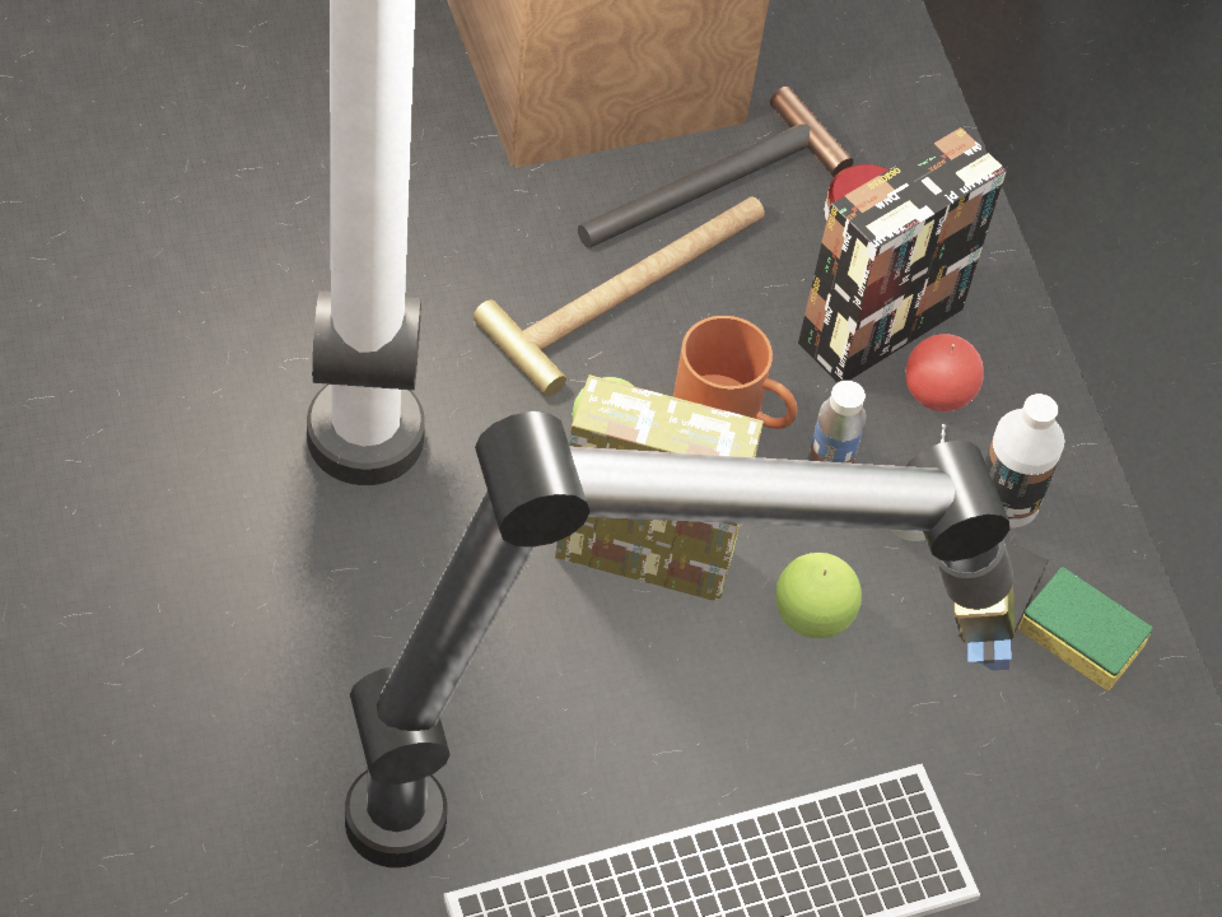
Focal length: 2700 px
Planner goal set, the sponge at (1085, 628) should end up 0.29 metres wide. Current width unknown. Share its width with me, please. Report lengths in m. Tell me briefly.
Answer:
For the sponge at (1085, 628), the width is 0.07 metres.
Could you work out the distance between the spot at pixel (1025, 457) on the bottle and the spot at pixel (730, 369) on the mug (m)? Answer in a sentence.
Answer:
Going straight from the spot at pixel (1025, 457) on the bottle to the spot at pixel (730, 369) on the mug covers 0.31 metres.
